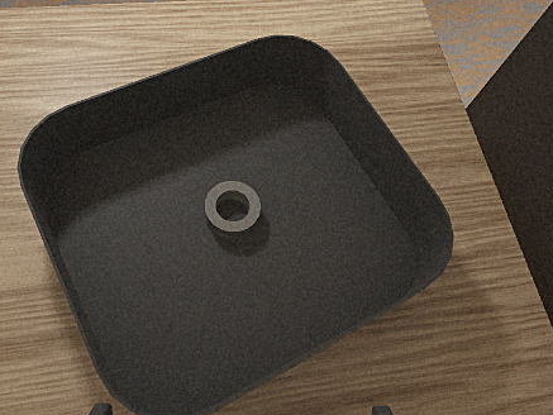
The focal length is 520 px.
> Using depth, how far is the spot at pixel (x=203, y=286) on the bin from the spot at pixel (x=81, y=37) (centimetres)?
31.5
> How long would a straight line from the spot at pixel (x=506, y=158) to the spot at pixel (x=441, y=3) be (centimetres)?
106.7
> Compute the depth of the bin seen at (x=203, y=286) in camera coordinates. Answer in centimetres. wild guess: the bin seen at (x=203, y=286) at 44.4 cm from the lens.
46
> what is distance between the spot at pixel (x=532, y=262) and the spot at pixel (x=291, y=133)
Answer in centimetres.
53.2
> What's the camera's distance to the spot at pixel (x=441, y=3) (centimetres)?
175
